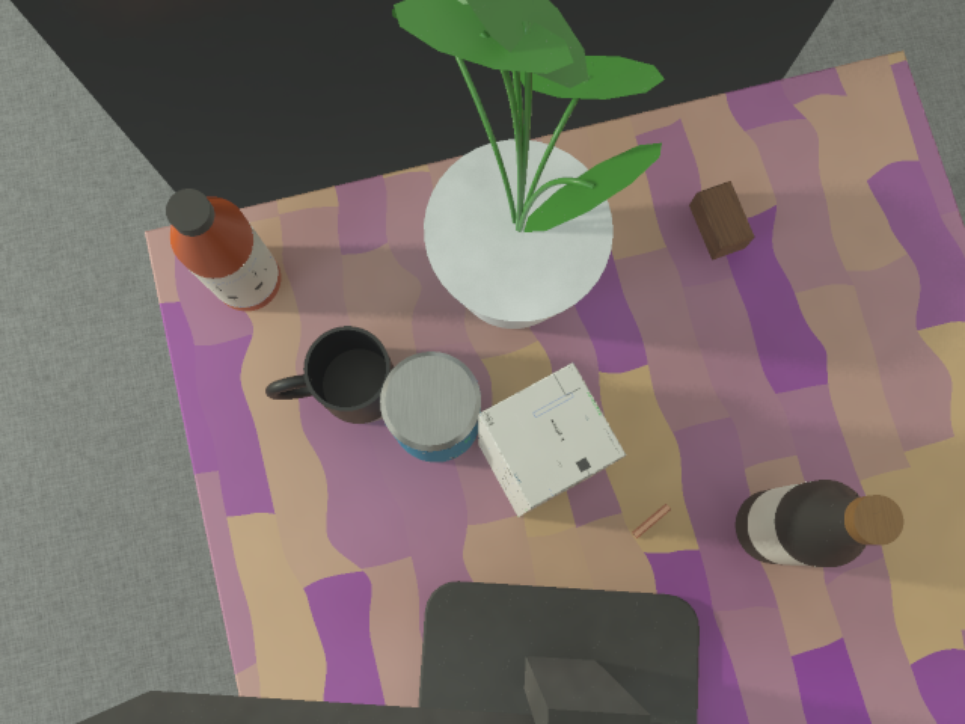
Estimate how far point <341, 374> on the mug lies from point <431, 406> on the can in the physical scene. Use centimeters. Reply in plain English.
The segment joining point <431, 406> on the can and point <341, 374> on the mug has a length of 13.9 centimetres.
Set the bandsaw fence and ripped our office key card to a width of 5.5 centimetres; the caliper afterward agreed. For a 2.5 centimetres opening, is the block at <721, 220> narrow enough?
No.
